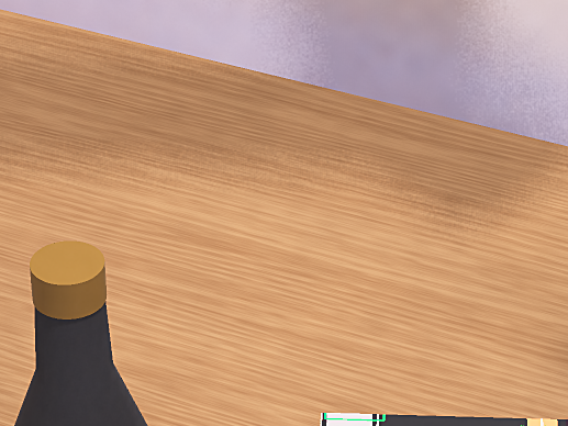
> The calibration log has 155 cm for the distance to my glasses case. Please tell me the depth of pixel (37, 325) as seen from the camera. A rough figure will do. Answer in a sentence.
That's 99 cm.
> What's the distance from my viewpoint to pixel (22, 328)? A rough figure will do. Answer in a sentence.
That's 133 cm.
